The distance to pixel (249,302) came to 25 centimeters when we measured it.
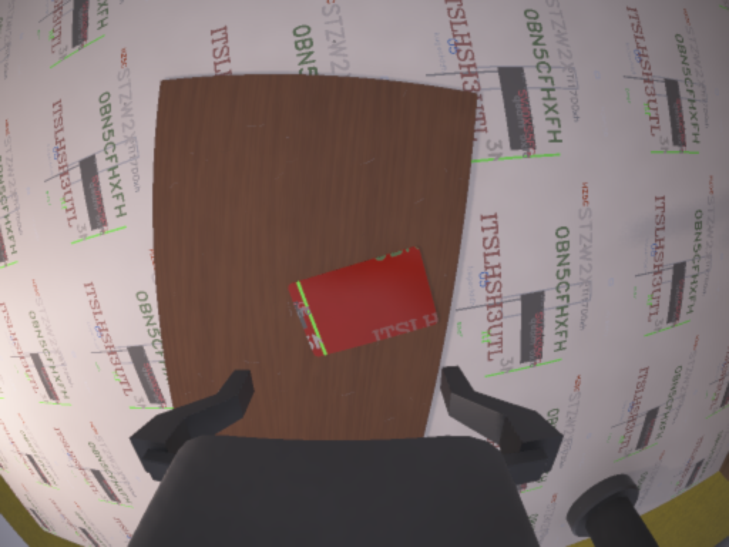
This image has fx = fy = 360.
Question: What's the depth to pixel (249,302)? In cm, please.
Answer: The camera is 25 centimeters from pixel (249,302).

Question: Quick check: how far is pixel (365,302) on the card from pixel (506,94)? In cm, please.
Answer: I get 17.3 centimeters.

